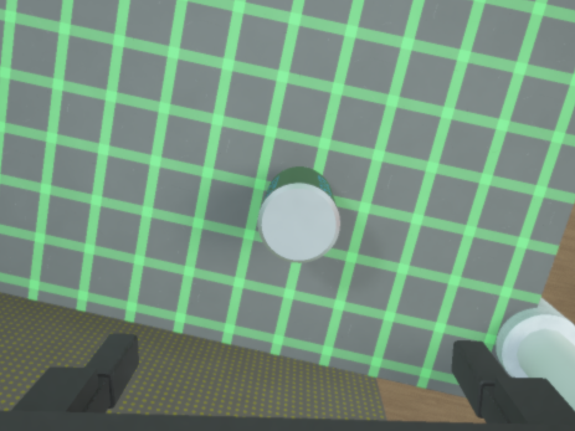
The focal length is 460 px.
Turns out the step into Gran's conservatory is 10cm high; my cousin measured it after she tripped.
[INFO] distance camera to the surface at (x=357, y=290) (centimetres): 54
